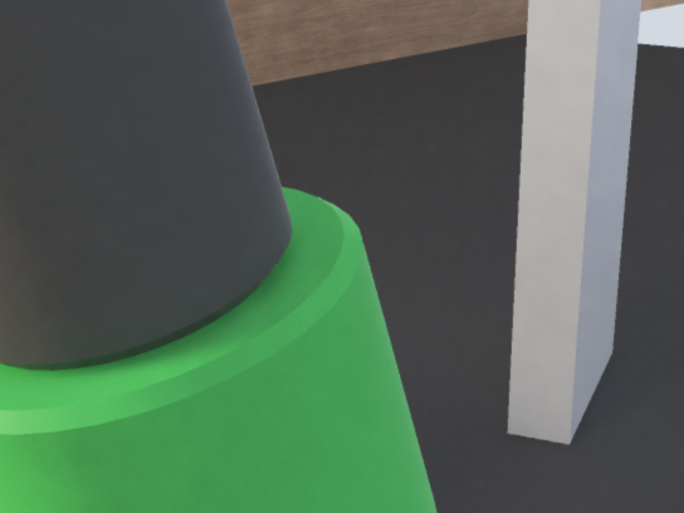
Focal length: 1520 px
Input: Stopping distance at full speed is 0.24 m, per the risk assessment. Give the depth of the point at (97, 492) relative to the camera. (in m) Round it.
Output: around 0.23 m
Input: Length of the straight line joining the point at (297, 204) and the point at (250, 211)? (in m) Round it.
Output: around 0.03 m
